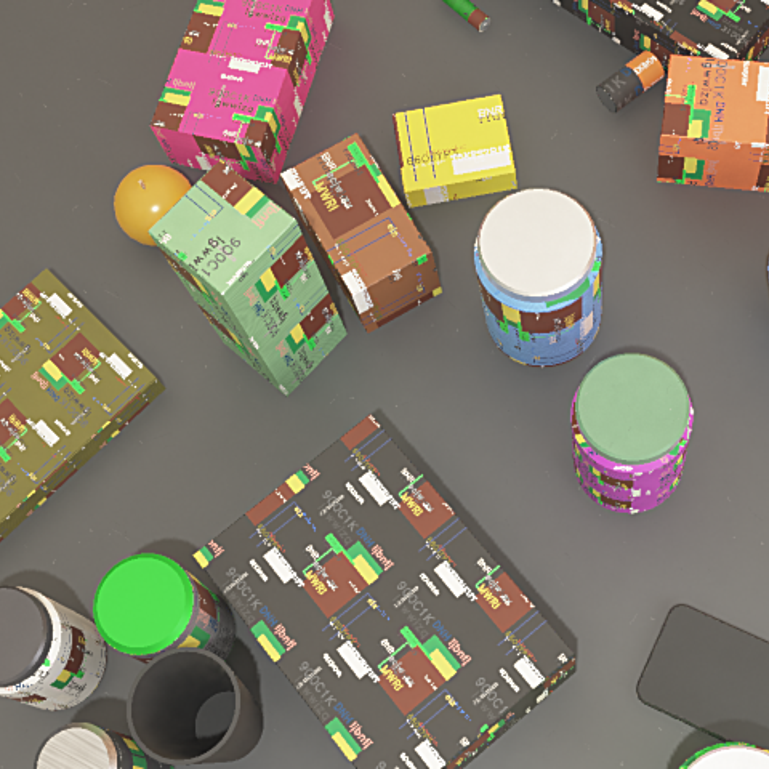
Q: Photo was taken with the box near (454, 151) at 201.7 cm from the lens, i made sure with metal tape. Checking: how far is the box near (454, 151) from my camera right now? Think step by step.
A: Depth ≈ 201.7 cm (given)
So the depth is 201.7 cm.
